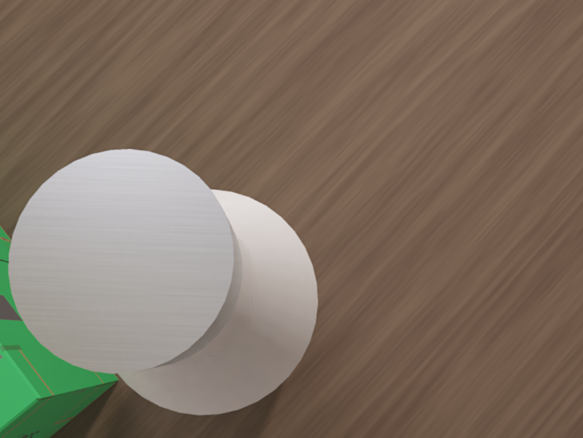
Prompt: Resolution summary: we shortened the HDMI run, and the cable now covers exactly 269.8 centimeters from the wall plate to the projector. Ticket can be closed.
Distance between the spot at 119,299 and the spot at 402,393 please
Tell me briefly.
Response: approx 24.4 centimeters

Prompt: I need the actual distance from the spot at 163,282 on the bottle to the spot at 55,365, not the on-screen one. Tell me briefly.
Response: About 17.8 centimeters, straight-line.

